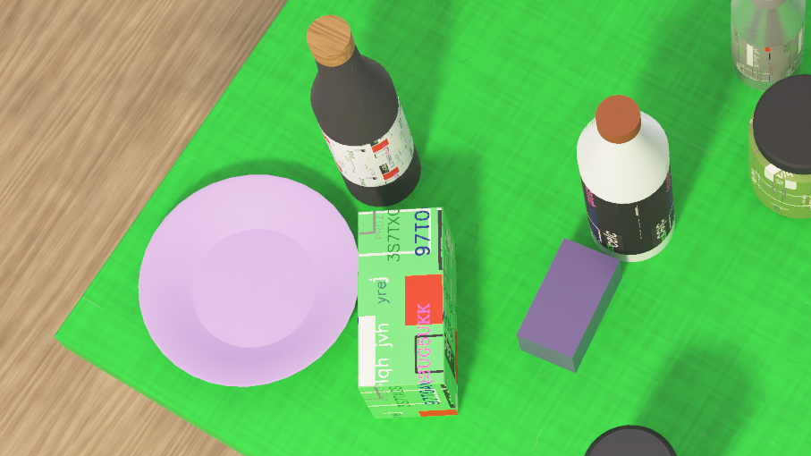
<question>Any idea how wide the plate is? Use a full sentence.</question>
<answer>Measured across, the plate comes to 0.17 m.</answer>
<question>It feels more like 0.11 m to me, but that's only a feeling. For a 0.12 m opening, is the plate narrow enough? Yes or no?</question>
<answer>no</answer>
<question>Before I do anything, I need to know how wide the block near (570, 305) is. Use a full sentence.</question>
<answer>The block near (570, 305) measures 0.05 m across.</answer>
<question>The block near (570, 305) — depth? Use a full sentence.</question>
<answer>The distance from the camera to the block near (570, 305) is 1.61 m.</answer>
